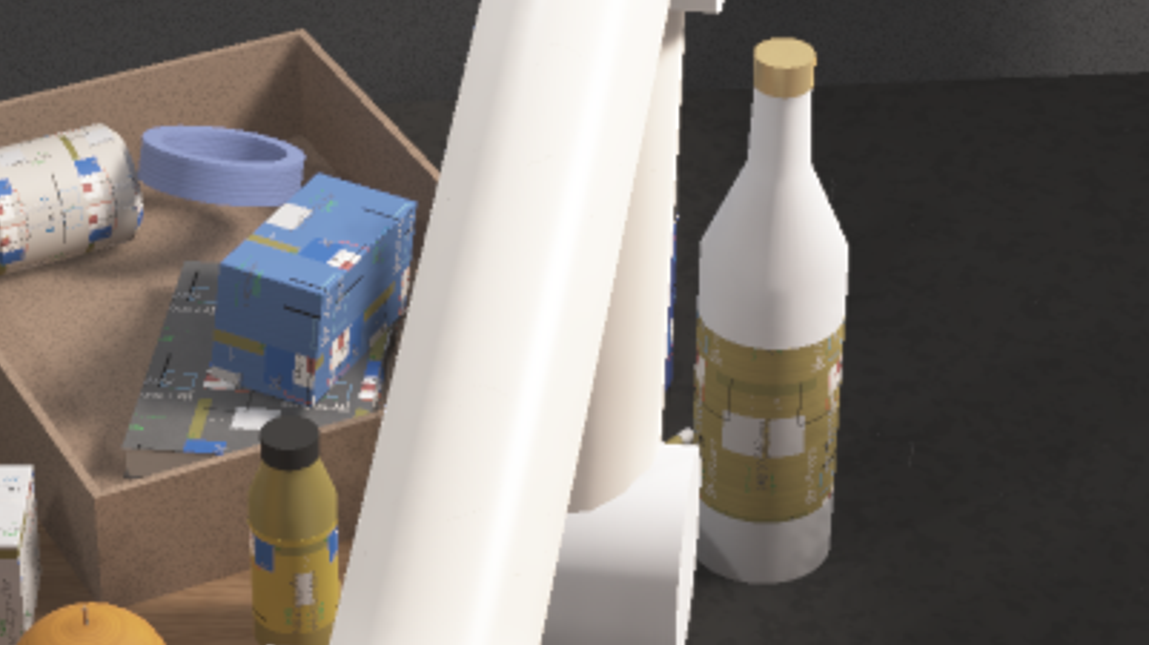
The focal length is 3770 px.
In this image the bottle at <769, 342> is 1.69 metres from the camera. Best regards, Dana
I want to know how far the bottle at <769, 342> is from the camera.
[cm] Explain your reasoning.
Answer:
Depth = 169.0 cm (from the question)
No estimate is needed, so the answer is 169.0 cm.
